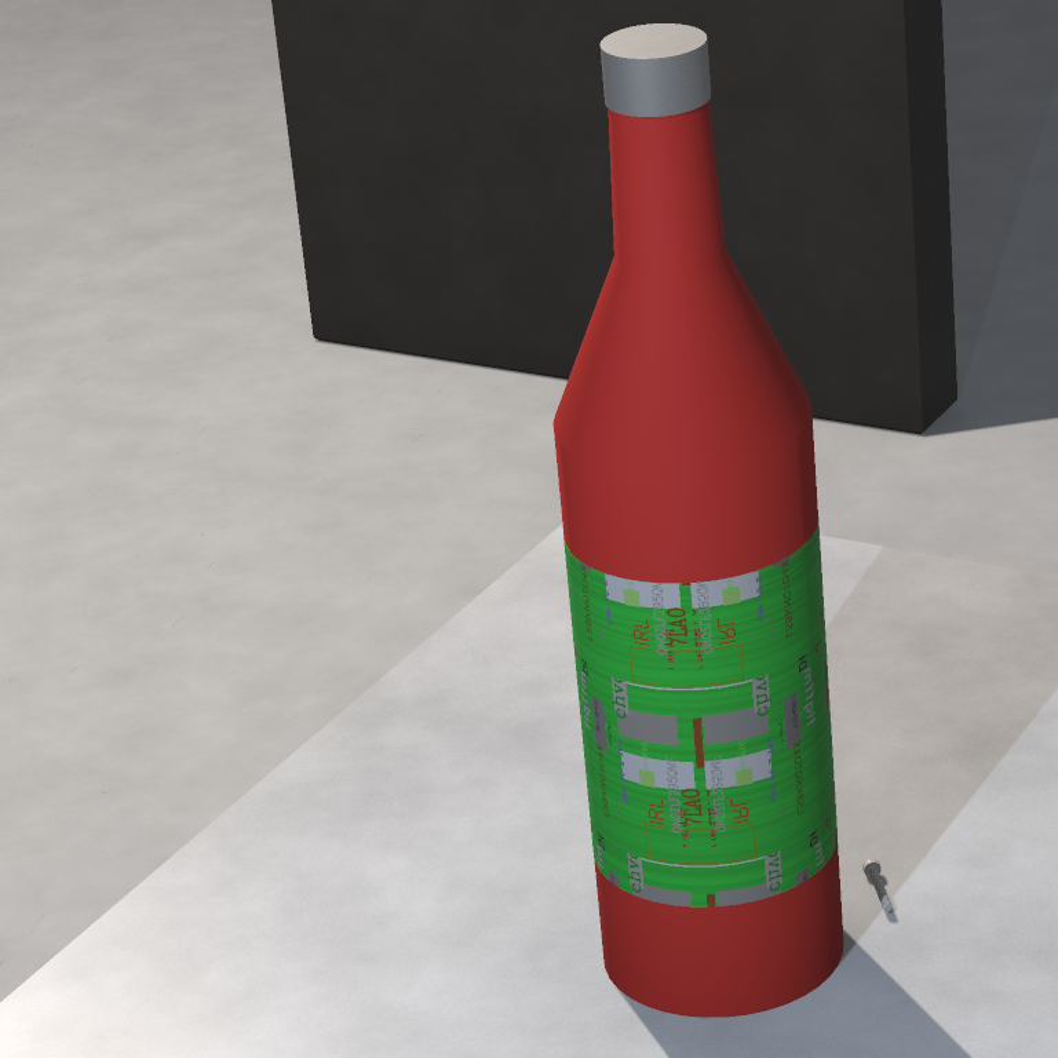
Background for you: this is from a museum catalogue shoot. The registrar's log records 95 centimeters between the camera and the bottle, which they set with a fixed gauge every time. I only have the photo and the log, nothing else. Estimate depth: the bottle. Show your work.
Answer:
Depth = 95.0 cm, as given
There's nothing to calculate: the depth is 95.0 cm.
